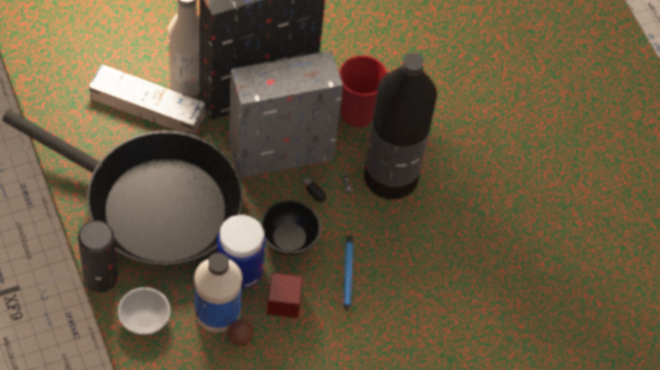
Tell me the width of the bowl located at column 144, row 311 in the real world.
About 0.08 metres.
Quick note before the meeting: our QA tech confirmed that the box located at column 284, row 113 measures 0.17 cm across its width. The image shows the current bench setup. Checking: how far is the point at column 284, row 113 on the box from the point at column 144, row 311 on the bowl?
About 0.37 metres.
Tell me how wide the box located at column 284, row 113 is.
0.17 cm can't be right. It looks like about 0.17 metres.
